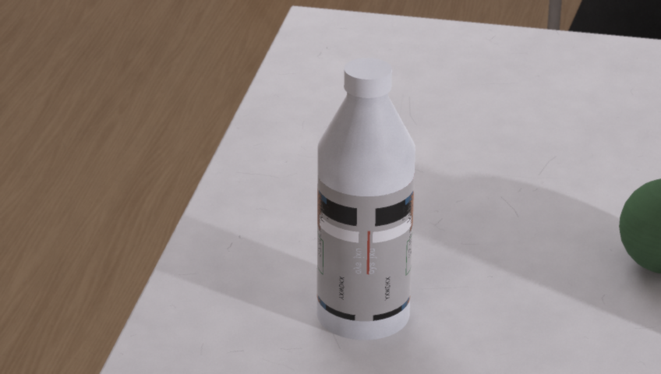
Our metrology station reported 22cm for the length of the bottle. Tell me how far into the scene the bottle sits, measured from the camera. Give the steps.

Physical size = 22.0 cm (your figure)
Endpoints: (361, 339), (369, 58)
Size in pixels = sqrt((369 - 361)^2 + (339 - 58)^2) = 281 px
Focal length ≈ 1870 px
Distance = focal length * physical size / size in pixels = 1870 * 22.0 / 281 = 146.4 cm
